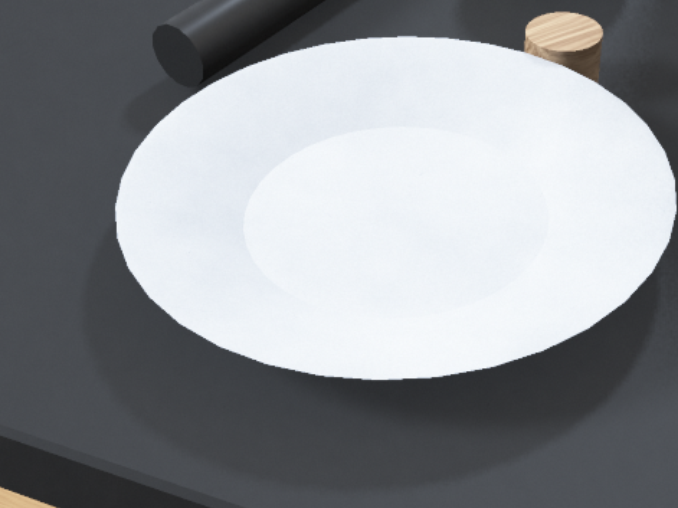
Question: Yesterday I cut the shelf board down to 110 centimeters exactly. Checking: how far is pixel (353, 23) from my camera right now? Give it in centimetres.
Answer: 47

